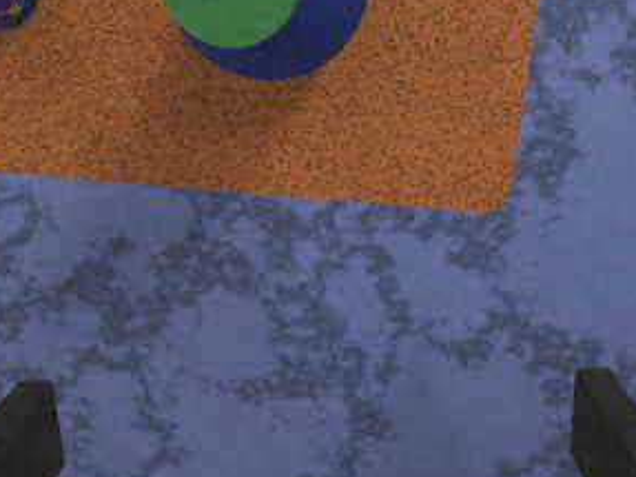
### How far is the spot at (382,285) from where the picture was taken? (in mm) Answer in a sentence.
The camera sees the spot at (382,285) at a depth of 370 millimeters.

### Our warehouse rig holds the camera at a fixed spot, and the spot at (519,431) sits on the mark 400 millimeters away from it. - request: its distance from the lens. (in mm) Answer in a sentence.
Relative to the camera, the spot at (519,431) sits at a depth of 400 millimeters.

